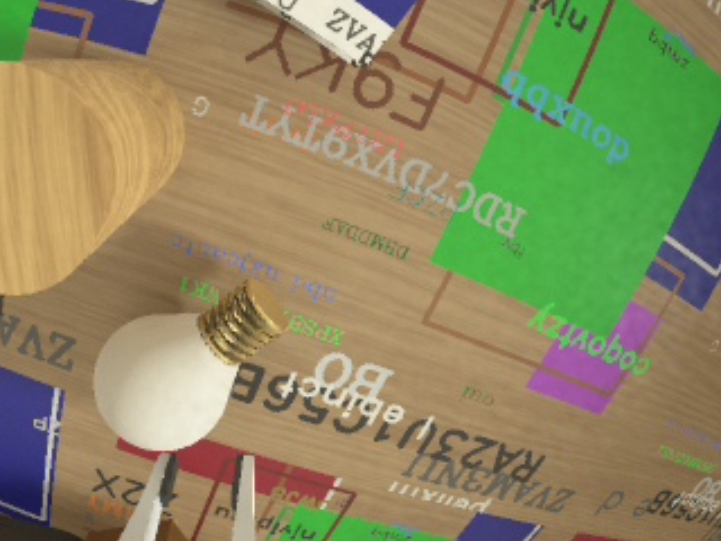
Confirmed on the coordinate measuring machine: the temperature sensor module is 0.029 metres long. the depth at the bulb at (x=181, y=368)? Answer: 0.1 metres
